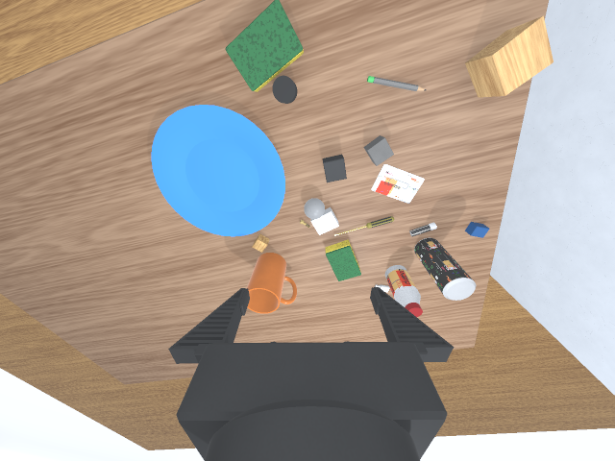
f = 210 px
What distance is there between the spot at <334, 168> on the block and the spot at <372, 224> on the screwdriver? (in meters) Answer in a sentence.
A string stretched from the spot at <334, 168> on the block to the spot at <372, 224> on the screwdriver would measure 0.151 m.

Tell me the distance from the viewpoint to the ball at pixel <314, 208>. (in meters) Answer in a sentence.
The distance from the camera to the ball at pixel <314, 208> is 0.399 m.

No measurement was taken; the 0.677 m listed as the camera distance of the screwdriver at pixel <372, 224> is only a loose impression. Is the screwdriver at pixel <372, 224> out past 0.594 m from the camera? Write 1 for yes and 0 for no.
0

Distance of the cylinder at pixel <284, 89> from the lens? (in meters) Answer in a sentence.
Seen from the camera, the cylinder at pixel <284, 89> lies at a depth of 0.311 m.

